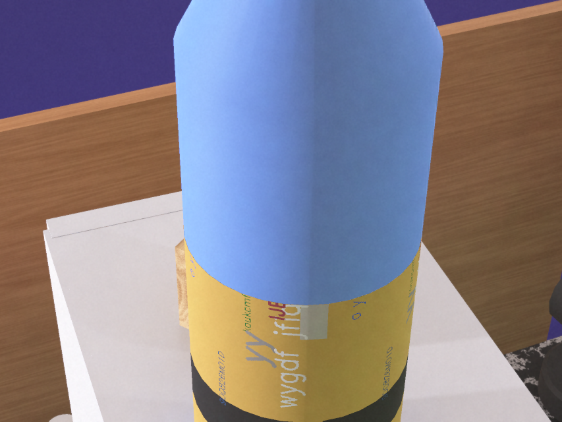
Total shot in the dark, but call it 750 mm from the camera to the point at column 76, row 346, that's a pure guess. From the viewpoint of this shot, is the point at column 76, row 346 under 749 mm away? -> Yes.
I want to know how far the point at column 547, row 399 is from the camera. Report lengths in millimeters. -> 1095 mm.
